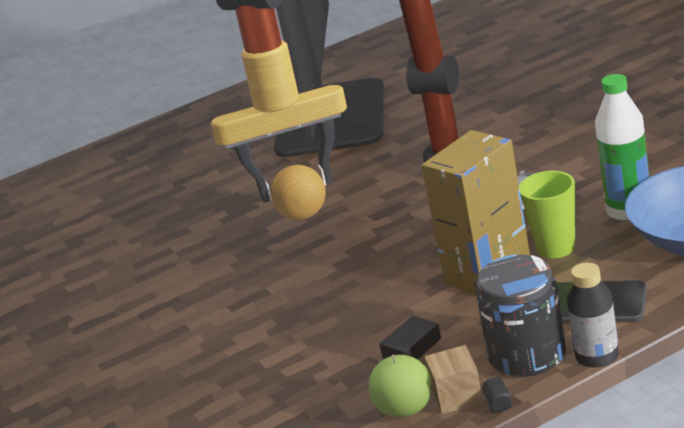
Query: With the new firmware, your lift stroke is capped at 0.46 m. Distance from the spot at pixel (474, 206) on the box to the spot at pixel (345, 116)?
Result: It's about 0.58 m.
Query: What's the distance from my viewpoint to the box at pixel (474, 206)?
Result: 1.72 m from the camera.
